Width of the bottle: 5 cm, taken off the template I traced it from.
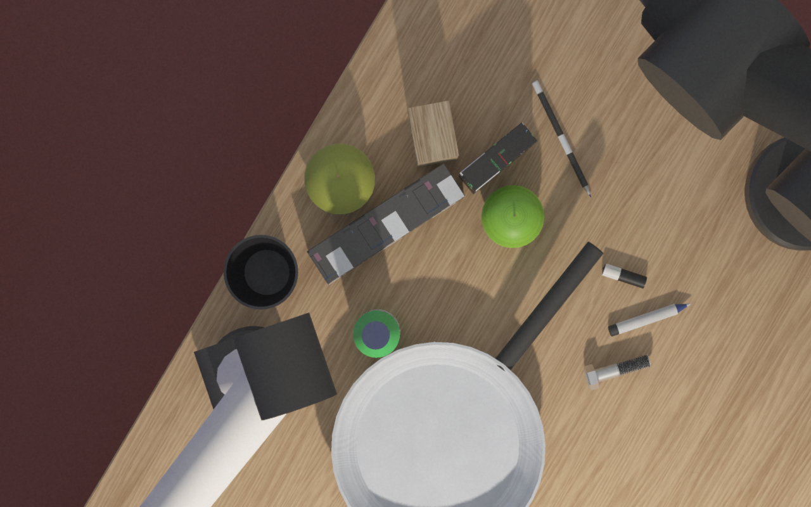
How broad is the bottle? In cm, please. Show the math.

Physical span = 5.0 cm (as stated)
No estimate is needed, so the answer is 5.0 cm.
